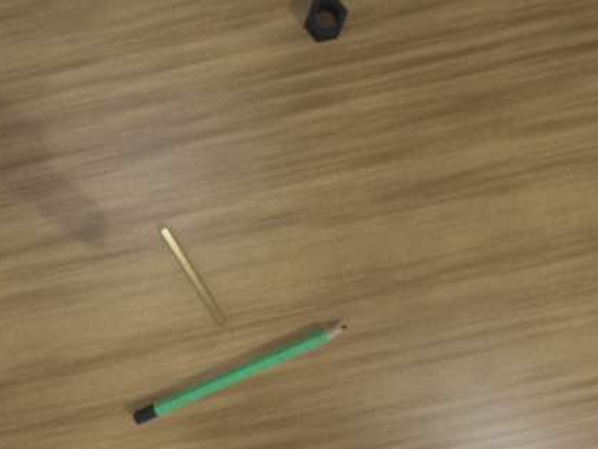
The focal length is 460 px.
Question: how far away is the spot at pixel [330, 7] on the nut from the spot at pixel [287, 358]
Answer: 19 cm.

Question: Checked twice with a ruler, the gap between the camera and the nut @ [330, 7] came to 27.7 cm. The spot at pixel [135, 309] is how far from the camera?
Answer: 26.7 cm.

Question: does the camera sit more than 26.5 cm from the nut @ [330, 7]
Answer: Yes.

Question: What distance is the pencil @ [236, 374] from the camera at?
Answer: 26.7 cm.

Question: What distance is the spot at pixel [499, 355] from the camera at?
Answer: 29.5 cm.

